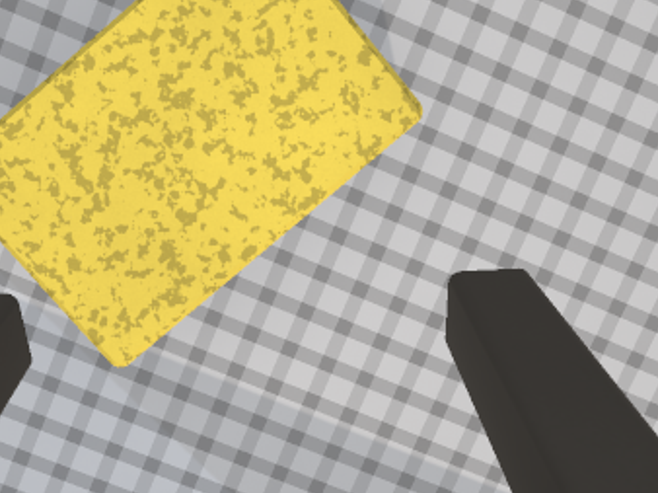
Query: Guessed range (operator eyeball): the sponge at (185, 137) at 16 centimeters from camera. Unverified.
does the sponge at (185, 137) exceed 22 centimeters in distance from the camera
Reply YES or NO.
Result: NO
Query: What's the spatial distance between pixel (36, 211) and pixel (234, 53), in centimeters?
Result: ~7 centimeters
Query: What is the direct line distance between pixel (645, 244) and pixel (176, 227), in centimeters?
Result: Looks like 15 centimeters.
